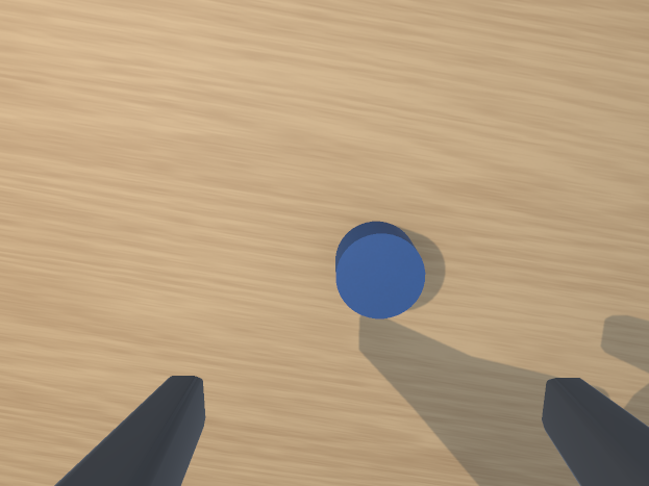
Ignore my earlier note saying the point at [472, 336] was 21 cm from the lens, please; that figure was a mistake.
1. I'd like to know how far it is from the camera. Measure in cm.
In camera coordinates, the point at [472, 336] has a depth of 22.3 cm.
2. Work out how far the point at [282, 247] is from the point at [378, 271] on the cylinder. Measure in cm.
The distance from the point at [378, 271] on the cylinder to the point at [282, 247] is 4.4 cm.
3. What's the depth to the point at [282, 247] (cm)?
The distance between the lens and the point at [282, 247] is 21.4 cm.
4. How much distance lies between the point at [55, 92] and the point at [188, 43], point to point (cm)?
The segment joining the point at [55, 92] and the point at [188, 43] has a length of 5.5 cm.
